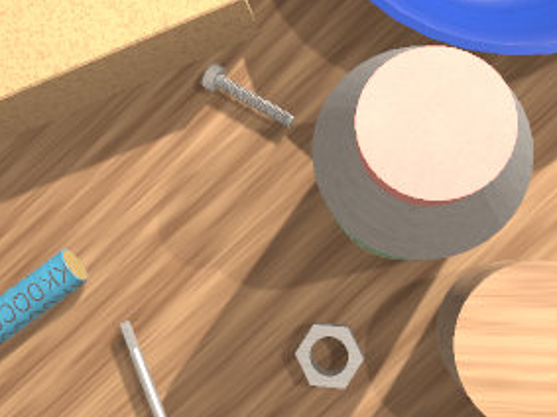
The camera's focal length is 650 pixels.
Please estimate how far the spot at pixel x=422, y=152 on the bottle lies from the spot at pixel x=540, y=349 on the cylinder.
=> 85 mm
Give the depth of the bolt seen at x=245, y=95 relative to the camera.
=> 230 mm
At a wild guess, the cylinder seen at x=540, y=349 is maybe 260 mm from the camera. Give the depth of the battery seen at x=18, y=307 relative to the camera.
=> 227 mm
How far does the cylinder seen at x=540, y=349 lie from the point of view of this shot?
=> 179 mm
